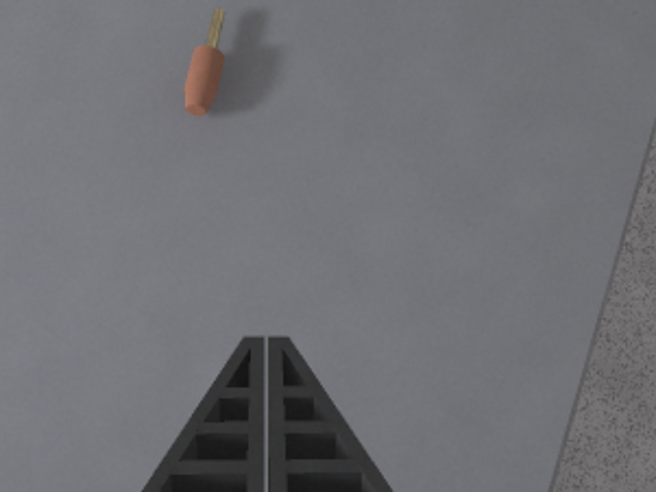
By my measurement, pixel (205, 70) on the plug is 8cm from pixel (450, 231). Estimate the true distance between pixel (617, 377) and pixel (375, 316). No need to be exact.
70cm.

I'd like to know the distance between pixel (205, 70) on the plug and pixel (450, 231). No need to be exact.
8cm.

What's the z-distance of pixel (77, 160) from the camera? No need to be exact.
23cm.

